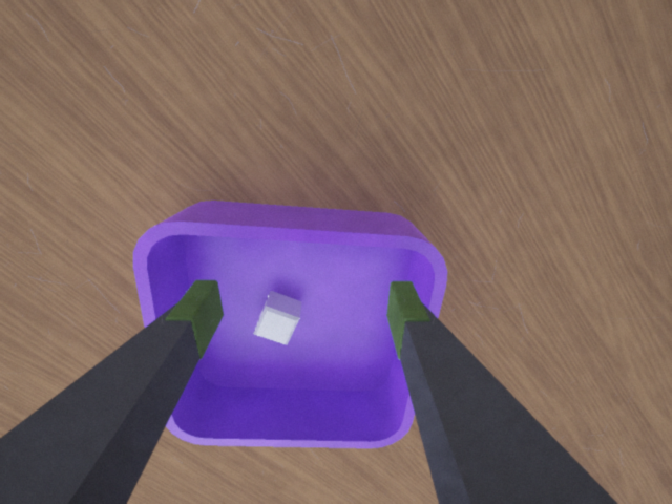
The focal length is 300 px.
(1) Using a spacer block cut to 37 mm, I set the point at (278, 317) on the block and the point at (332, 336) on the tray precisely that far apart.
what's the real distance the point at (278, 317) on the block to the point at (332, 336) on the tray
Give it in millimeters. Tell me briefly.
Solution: I get 37 mm.
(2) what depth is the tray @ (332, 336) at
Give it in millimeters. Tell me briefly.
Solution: The depth is 155 mm.
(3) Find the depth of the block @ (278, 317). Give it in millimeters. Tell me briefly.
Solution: The depth is 130 mm.
